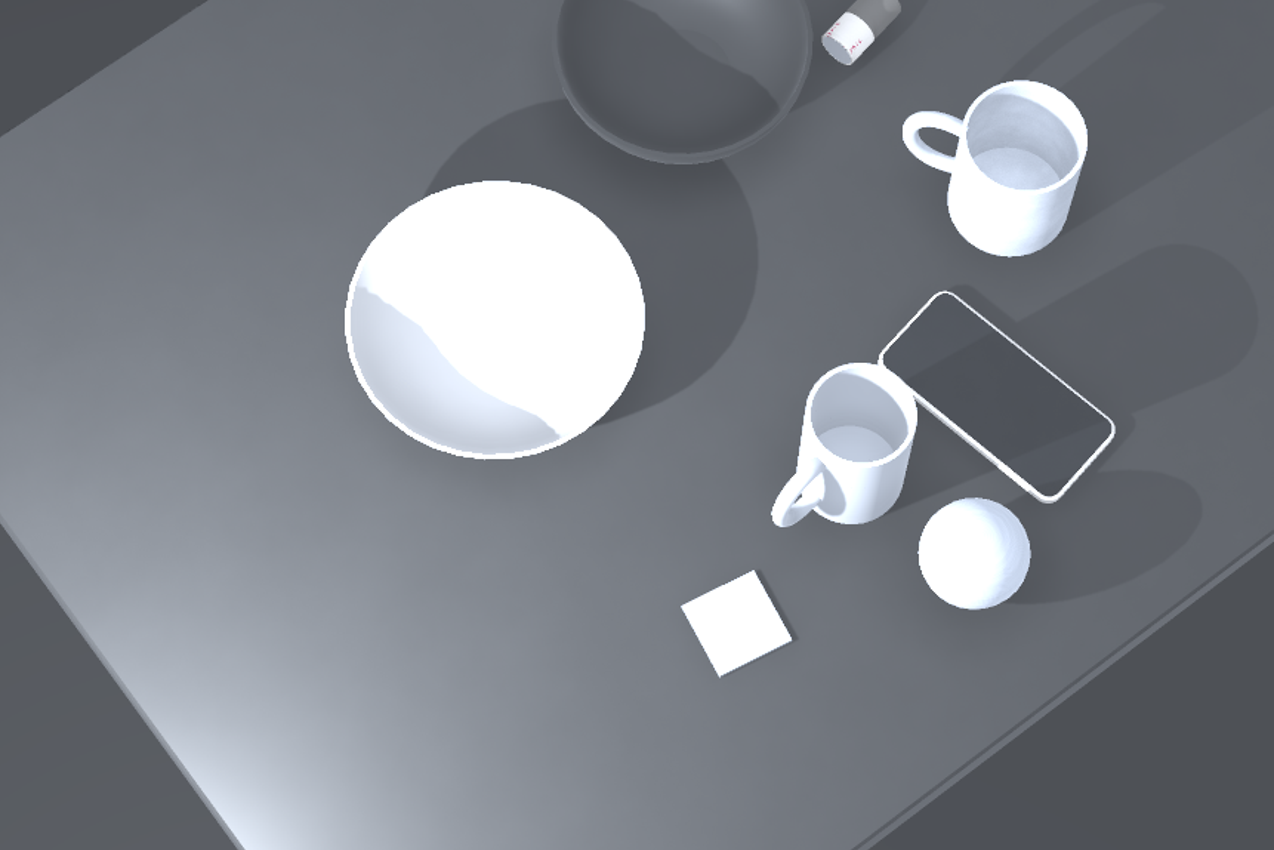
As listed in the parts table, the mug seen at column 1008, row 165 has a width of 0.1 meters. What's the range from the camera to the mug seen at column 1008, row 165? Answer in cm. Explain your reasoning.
Actual size = 10.0 cm (your figure)
Edge pixels: (947, 199), (1081, 118)
Apparent size = sqrt((1081 - 947)^2 + (199 - 118)^2) = 157 px
Focal length: about 3470 px
Depth = focal length * actual size / apparent size = 3470 * 10.0 / 157 = 221.0 cm
